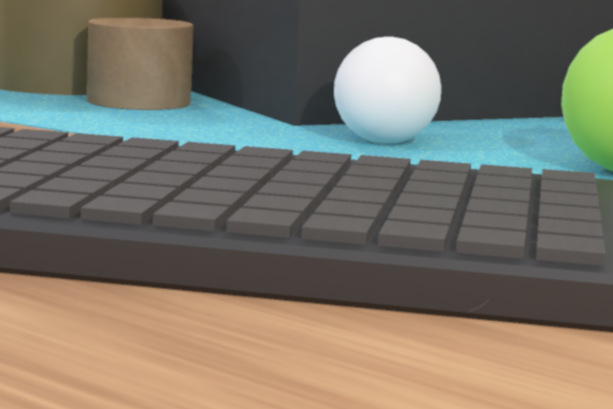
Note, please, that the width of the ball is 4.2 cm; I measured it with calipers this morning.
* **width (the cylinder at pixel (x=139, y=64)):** 4.7 cm
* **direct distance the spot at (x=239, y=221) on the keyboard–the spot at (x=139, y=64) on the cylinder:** 29.9 cm
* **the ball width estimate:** 4.2 cm
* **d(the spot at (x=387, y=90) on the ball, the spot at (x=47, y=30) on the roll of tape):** 19.4 cm
